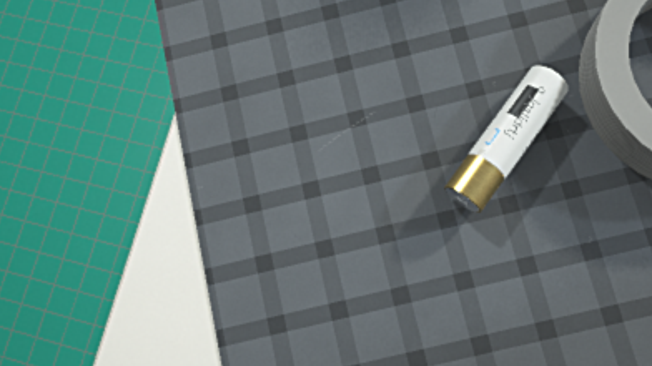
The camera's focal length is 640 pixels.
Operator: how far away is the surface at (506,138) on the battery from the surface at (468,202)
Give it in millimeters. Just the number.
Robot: 30
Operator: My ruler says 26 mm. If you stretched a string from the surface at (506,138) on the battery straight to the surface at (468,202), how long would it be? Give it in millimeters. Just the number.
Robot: 26
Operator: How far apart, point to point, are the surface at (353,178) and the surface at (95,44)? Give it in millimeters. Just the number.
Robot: 922
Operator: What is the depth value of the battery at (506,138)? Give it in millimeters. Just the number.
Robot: 227
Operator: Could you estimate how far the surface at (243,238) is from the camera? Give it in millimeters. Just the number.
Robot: 245
